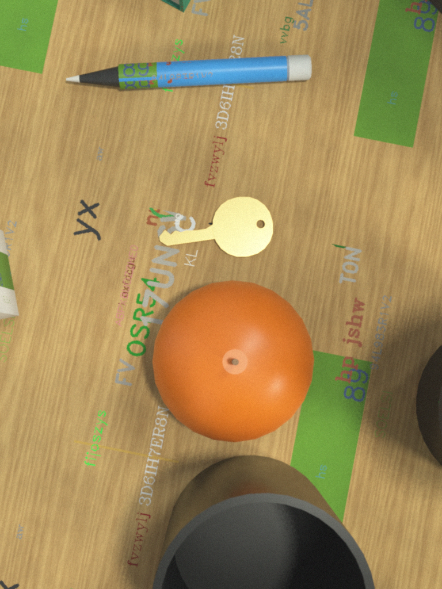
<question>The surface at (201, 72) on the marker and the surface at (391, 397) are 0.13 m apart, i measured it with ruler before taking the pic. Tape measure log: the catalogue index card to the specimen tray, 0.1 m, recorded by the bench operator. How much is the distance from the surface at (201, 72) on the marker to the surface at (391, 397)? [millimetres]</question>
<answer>The direct distance between the surface at (201, 72) on the marker and the surface at (391, 397) works out to 130mm.</answer>
